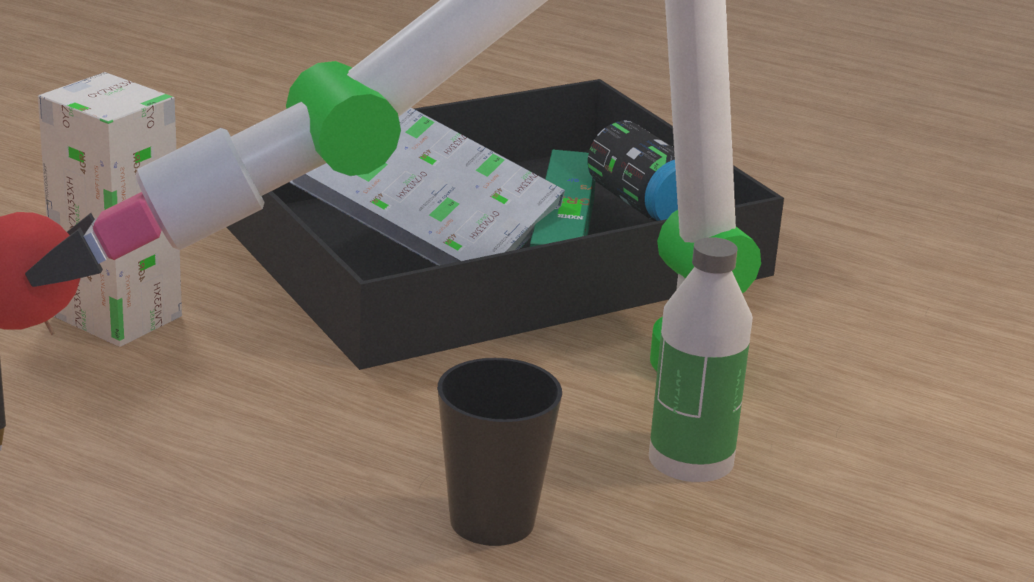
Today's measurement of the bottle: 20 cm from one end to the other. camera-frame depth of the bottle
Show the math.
Physical size = 20.0 cm (given)
Edges: (687, 481), (717, 237)
Apparent size = sqrt((717 - 687)^2 + (481 - 237)^2) = 246 px
Focal length ≈ 1860 px
Depth = focal length * physical size / apparent size = 1860 * 20.0 / 246 = 151.2 cm
